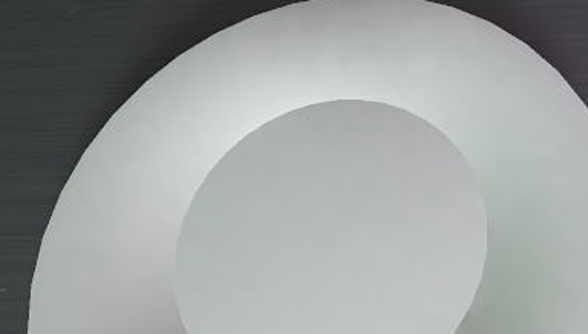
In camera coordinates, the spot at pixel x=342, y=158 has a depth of 197mm.
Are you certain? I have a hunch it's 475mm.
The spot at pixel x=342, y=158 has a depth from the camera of 197mm.
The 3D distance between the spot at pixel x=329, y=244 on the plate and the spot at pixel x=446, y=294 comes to 38mm.
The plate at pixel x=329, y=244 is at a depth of 184mm.
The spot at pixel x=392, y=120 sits 197mm from the camera.
